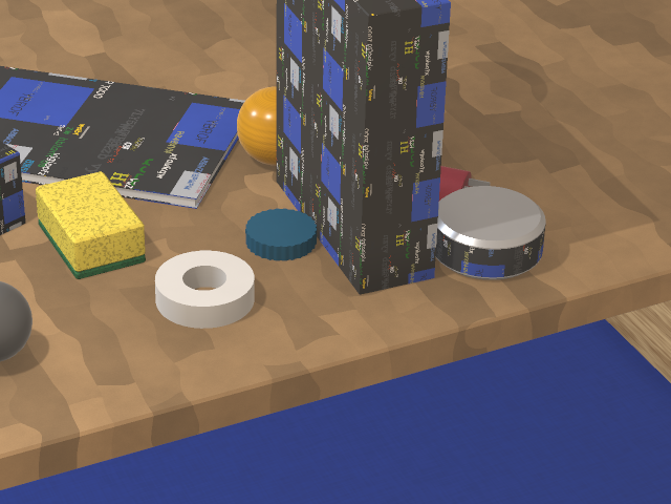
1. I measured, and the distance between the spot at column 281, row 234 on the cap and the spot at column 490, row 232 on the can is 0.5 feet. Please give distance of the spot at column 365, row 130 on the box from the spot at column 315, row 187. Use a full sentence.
The Euclidean distance from the spot at column 365, row 130 on the box to the spot at column 315, row 187 measures 0.4 feet.
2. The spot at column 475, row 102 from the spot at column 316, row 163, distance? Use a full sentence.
Measured in 3D, the distance from the spot at column 475, row 102 to the spot at column 316, row 163 is 0.8 feet.
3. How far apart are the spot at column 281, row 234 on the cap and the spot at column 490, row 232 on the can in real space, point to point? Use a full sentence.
A string stretched from the spot at column 281, row 234 on the cap to the spot at column 490, row 232 on the can would measure 0.5 feet.
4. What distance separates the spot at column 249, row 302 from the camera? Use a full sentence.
Along the camera's viewing axis, the spot at column 249, row 302 is 4.1 feet out.
